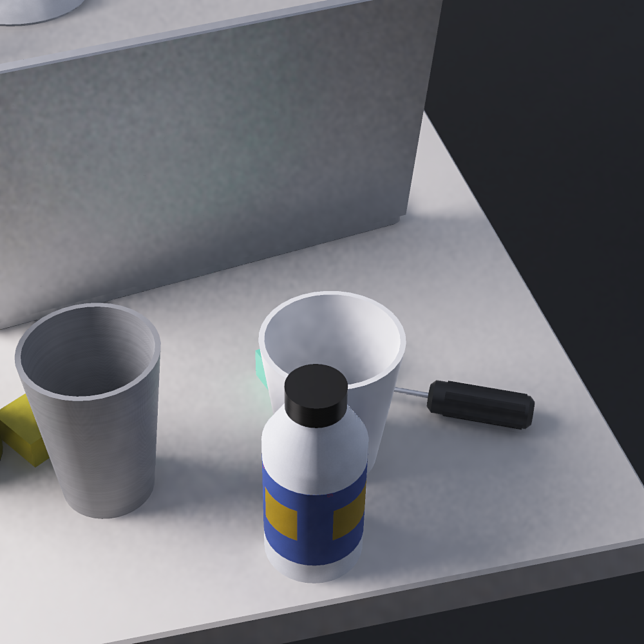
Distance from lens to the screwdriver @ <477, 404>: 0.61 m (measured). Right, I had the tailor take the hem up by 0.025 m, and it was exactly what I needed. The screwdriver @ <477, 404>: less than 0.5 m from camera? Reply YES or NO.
NO
